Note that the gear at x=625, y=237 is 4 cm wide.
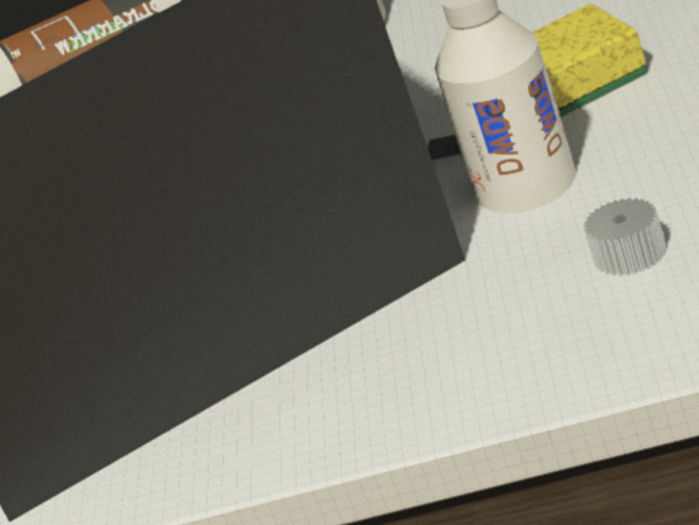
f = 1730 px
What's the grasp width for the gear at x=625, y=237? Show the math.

True span ≈ 4.0 cm (given)
Answer: 4.0 cm
